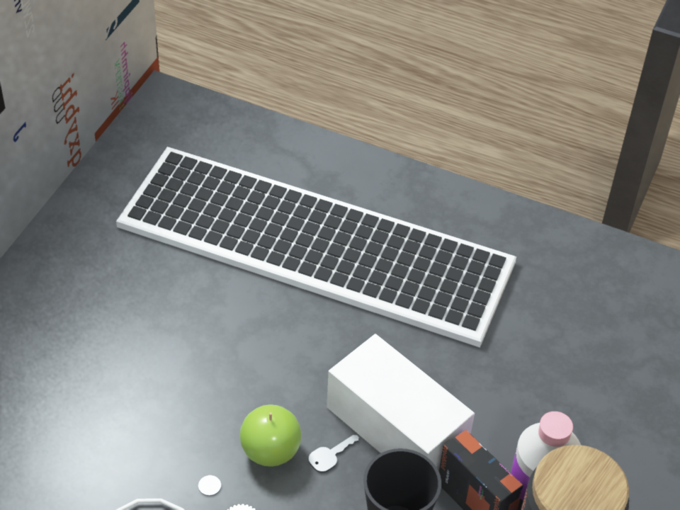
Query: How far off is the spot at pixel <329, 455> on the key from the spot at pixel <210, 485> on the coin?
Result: About 0.4 ft
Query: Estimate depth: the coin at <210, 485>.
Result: About 4.5 ft
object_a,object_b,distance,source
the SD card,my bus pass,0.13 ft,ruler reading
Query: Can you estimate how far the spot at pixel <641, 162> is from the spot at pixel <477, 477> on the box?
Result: About 4 ft
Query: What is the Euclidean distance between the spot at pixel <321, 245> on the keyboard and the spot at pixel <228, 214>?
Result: About 0.4 ft
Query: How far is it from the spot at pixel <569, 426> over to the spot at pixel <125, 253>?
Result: About 1.8 ft
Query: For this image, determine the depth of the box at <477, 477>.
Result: About 4.3 ft
